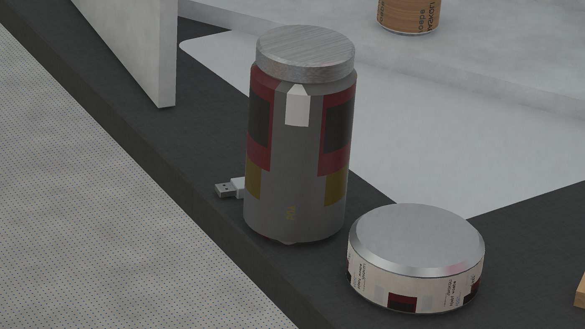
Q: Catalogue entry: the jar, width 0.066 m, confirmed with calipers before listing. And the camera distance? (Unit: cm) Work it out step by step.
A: Physical span = 6.6 cm, as given
Endpoints: (247, 131), (351, 139)
Span in pixels = sqrt((351 - 247)^2 + (139 - 131)^2) = 104 px
Focal length ≈ 1430 px
Depth = focal length * physical span / span in pixels = 1430 * 6.6 / 104 = 90.8 cm
